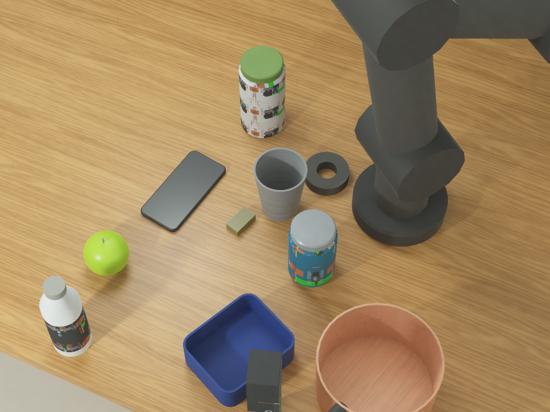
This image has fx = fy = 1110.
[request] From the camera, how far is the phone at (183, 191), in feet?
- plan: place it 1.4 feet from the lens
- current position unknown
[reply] 5.6 feet
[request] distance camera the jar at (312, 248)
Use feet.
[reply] 5 feet
